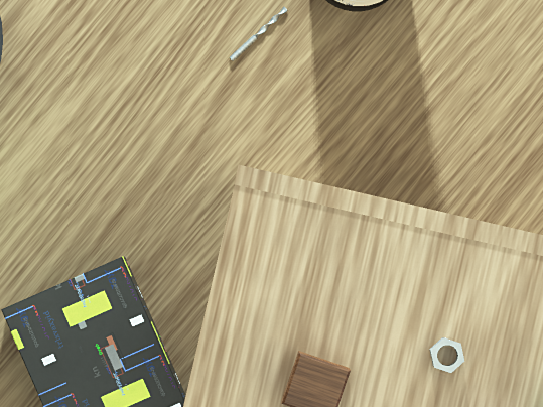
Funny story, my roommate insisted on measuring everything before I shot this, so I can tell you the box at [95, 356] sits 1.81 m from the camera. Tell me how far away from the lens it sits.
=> 1.81 m
